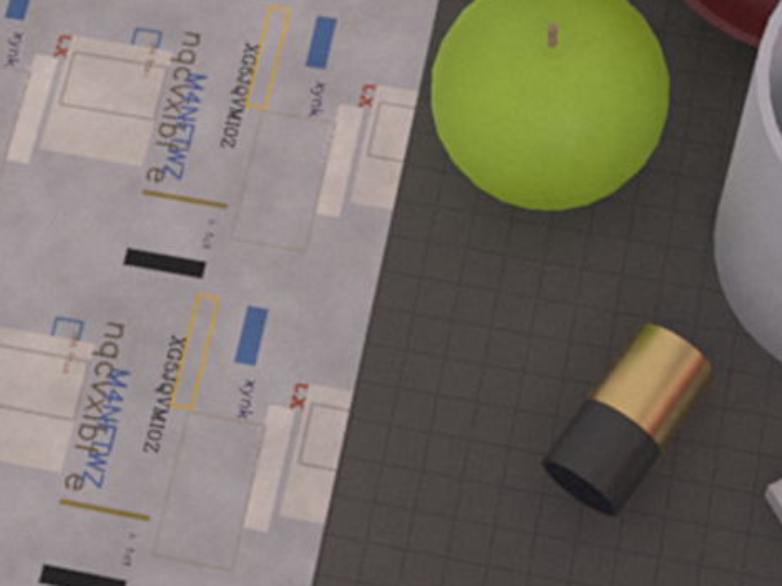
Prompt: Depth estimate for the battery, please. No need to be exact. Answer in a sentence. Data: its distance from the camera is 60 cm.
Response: The camera is separated from the battery by 60 cm.

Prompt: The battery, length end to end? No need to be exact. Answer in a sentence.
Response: The true length of the battery, not its pixel size, is 5 cm.

